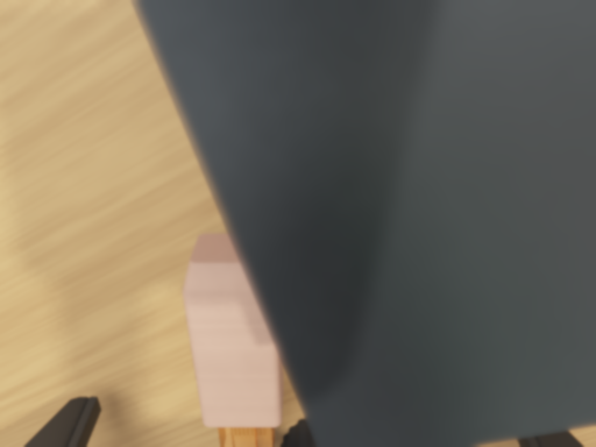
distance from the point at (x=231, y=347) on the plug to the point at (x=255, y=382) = 10 mm.
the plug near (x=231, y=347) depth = 93 mm.
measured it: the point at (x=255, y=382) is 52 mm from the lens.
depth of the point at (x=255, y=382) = 52 mm.
